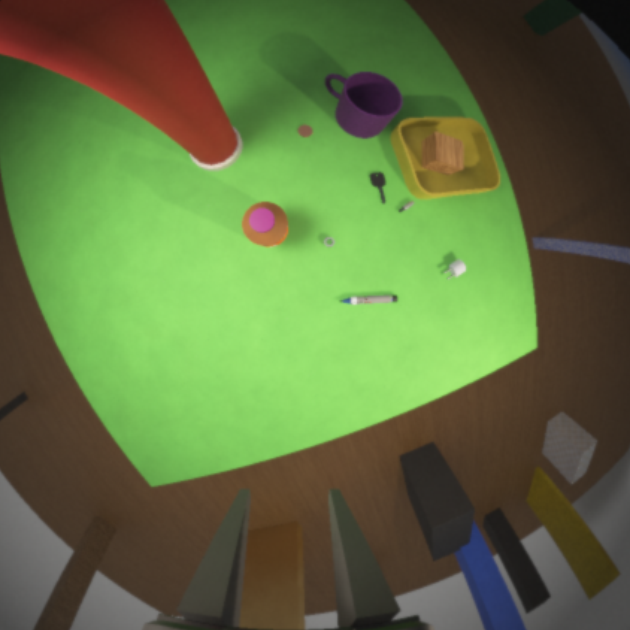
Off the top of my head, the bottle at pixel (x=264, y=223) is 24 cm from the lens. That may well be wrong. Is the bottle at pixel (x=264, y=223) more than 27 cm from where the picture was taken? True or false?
True
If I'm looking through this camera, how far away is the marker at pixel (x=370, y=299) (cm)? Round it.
Approx. 49 cm
